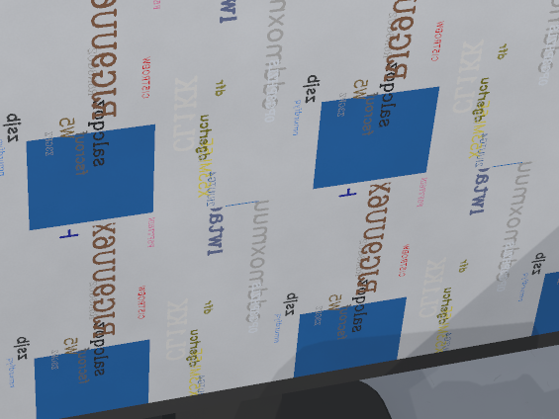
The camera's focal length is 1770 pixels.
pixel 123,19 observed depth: 694 millimetres
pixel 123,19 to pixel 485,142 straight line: 191 millimetres
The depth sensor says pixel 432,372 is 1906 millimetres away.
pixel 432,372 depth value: 1906 millimetres
